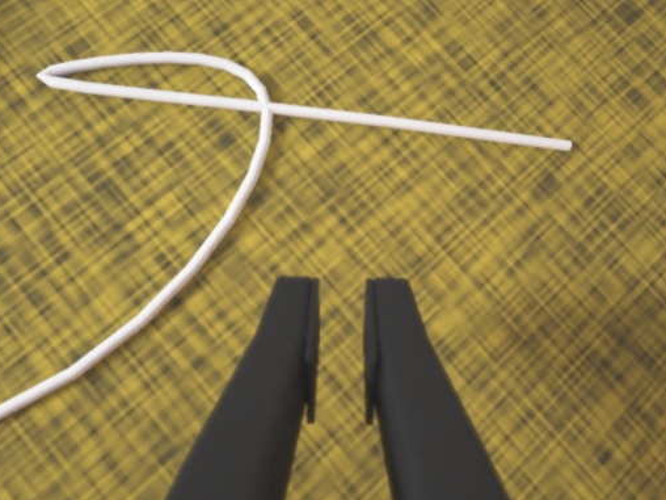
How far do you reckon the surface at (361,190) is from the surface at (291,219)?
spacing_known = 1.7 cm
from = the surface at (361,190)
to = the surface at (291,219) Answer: 1.7 cm.
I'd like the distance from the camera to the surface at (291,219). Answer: Around 11.9 cm.
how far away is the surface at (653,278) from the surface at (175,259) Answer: Around 10.8 cm.
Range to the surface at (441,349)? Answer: Around 11.7 cm.
